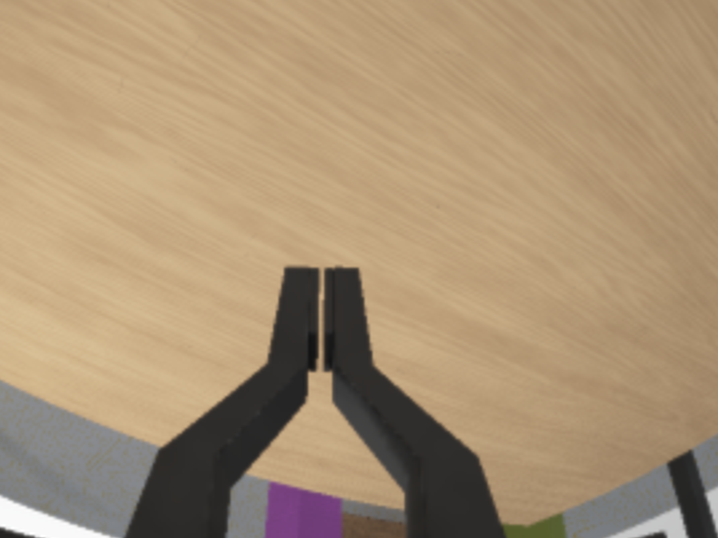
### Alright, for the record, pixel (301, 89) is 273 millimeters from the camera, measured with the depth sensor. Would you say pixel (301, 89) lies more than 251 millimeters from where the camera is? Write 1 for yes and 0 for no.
1

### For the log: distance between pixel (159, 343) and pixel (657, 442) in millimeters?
677 millimeters

